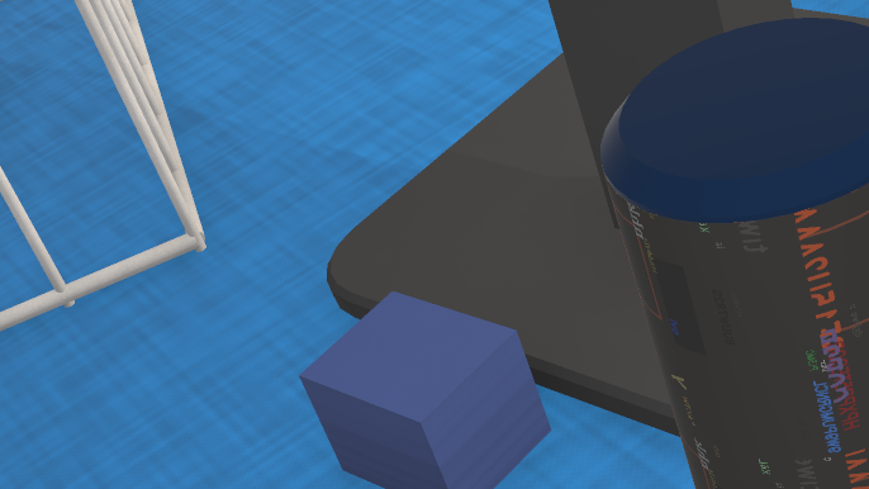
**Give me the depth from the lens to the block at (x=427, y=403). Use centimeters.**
39.9 cm

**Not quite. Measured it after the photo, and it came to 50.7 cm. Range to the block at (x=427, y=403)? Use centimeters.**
50.7 cm

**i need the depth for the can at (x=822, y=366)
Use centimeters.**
33.8 cm

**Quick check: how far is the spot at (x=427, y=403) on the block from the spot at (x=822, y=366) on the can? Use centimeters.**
18.7 cm

